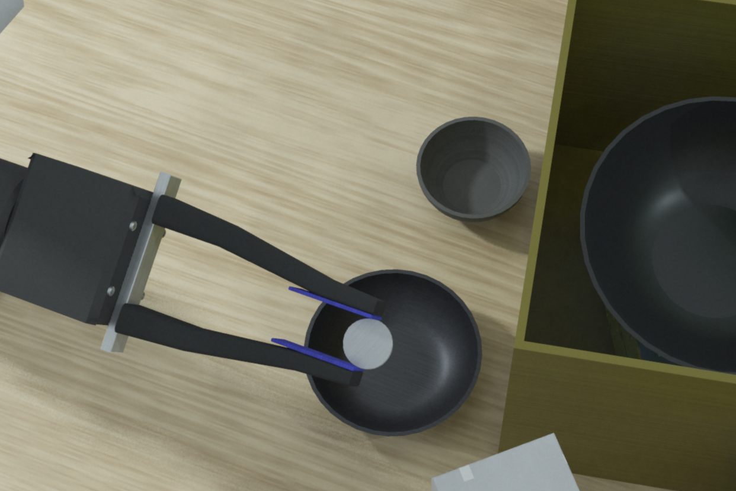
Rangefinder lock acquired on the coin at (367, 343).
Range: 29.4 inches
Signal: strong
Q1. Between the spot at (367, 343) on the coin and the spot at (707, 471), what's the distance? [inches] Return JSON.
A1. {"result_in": 14.4}

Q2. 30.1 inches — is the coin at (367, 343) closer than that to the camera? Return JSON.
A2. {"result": true}

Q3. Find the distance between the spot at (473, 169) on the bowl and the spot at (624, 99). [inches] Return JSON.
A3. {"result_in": 5.1}

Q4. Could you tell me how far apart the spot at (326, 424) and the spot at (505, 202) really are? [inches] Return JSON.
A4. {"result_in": 8.1}

